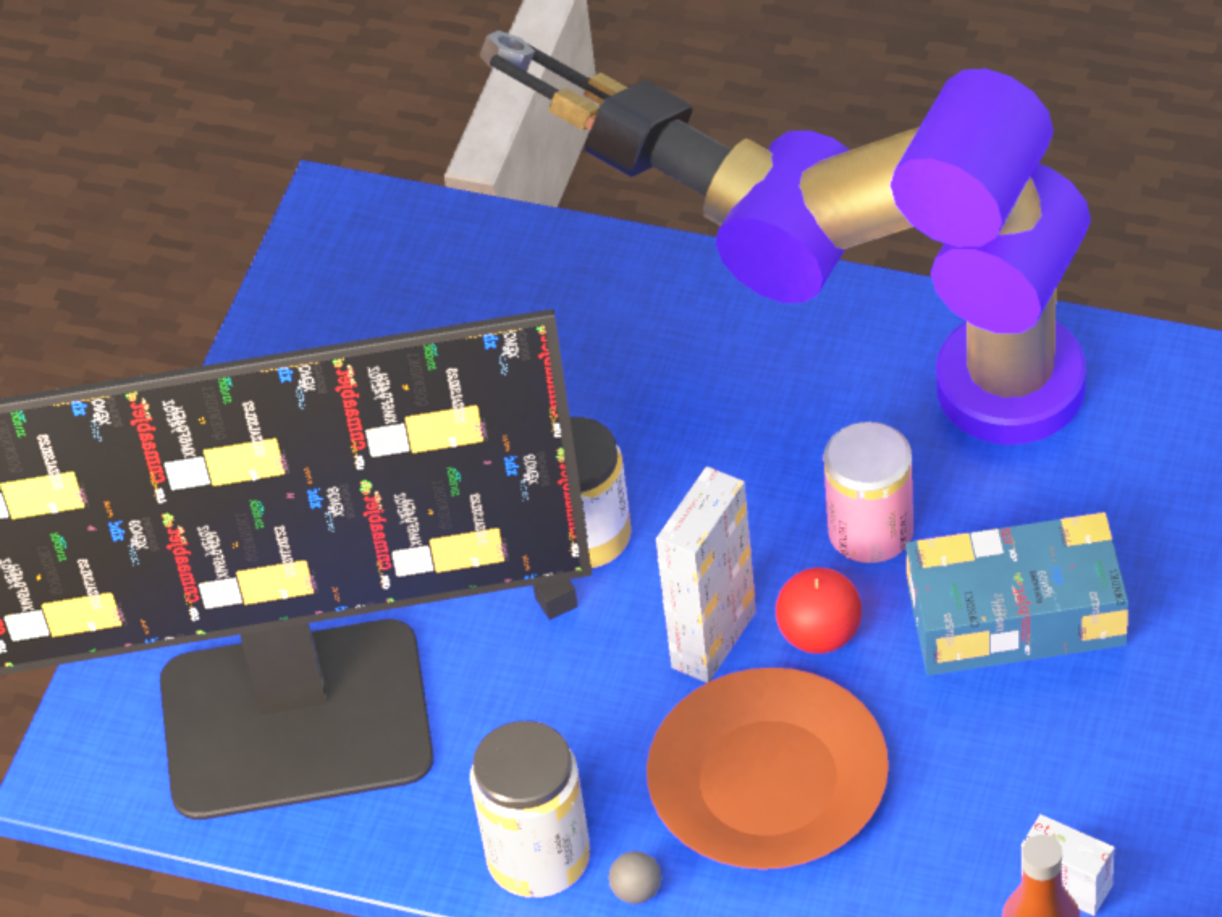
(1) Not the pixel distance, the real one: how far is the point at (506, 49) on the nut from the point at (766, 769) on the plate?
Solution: 0.68 m.
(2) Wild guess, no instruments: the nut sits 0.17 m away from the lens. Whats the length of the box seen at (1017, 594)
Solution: 0.17 m.
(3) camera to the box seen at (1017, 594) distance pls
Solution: 3.22 m.
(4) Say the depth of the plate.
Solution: 3.2 m.
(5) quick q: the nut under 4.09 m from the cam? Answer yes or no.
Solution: Yes.
